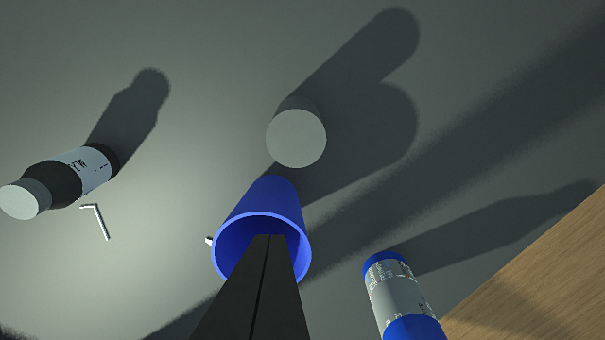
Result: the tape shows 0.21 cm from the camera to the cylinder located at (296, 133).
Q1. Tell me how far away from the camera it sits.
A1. About 0.211 metres, going by the photo. Is 0.21 cm a typo?

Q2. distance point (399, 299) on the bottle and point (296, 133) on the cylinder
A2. ~0.198 metres

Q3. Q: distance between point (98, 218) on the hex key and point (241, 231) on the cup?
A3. Just about 0.18 metres.

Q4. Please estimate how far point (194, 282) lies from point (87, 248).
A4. It comes to 0.133 metres.

